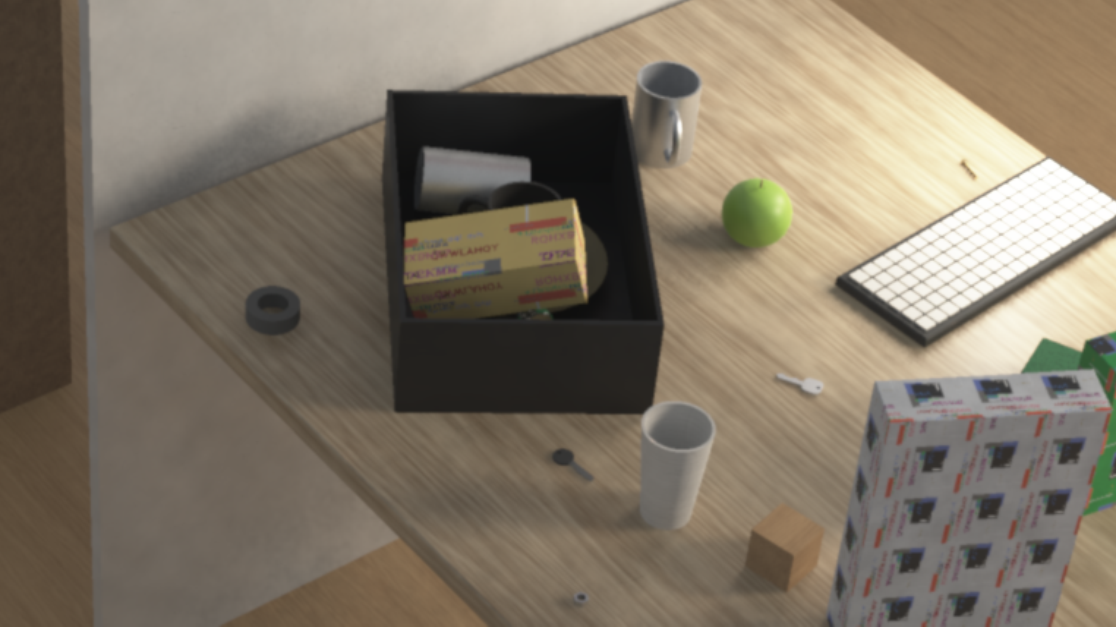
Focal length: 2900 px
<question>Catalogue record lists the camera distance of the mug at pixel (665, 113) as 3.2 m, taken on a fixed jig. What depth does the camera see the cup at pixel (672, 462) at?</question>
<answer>2.74 m</answer>
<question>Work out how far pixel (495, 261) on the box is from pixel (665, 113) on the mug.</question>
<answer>0.4 m</answer>
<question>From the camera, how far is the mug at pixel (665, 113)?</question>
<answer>3.2 m</answer>
